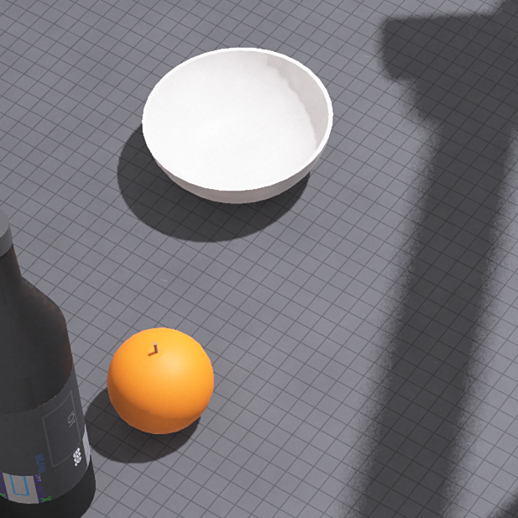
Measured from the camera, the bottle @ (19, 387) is 1.68 m away.
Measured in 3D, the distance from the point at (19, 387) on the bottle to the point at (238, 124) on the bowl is 0.43 m.
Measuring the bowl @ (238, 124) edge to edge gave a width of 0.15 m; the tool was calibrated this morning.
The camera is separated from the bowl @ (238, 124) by 2.11 m.
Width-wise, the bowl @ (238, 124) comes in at 0.15 m.
